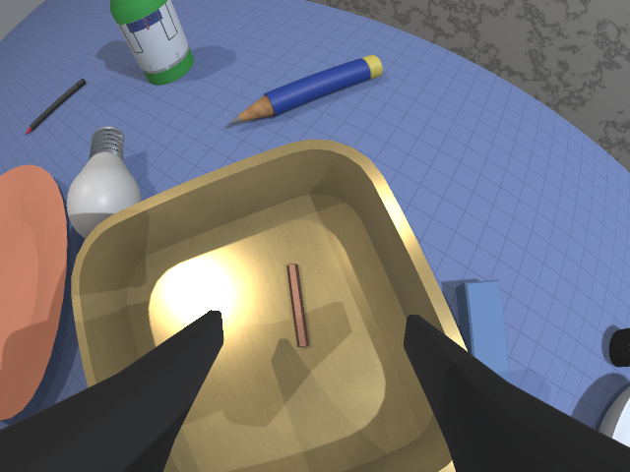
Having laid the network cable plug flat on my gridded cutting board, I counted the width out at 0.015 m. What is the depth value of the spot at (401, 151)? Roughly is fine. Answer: 0.2 m
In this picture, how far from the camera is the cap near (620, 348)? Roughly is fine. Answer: 0.14 m
